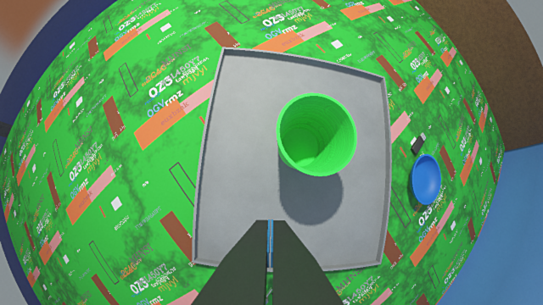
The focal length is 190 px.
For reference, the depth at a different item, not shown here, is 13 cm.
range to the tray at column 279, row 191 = 24 cm
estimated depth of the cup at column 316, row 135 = 24 cm
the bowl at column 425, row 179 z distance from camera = 26 cm
